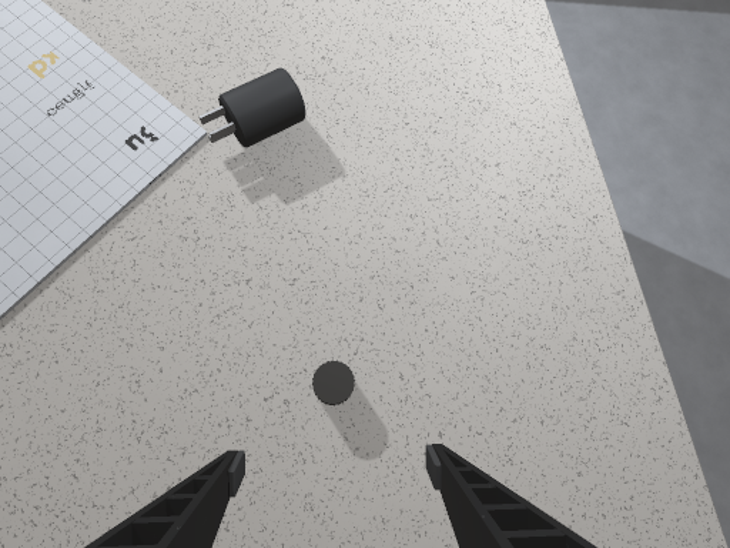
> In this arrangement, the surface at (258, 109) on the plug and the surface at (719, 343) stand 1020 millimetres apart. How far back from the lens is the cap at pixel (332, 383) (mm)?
That's 220 millimetres.
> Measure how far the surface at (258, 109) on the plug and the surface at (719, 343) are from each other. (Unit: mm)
The stated value is 1020 millimetres.
